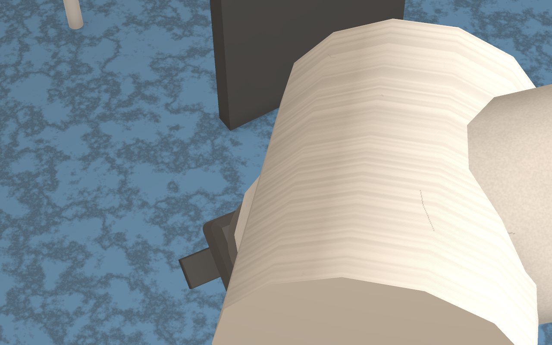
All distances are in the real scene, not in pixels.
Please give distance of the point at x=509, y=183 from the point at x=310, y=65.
9.3 cm.
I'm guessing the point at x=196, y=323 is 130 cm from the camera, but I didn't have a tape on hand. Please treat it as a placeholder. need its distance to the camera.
142.9 cm.
